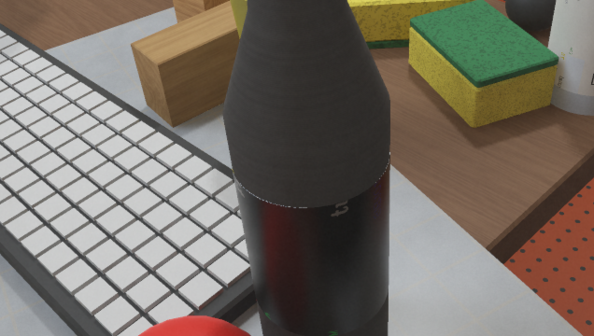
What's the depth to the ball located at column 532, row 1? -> About 50.5 centimetres.
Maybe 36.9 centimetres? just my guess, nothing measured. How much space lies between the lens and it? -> Depth: 50.5 centimetres.
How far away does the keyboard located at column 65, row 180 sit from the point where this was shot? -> Roughly 41.7 centimetres from the viewpoint.
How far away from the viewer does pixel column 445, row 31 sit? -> Estimated at 47.2 centimetres.
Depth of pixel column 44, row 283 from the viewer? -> 36 centimetres.
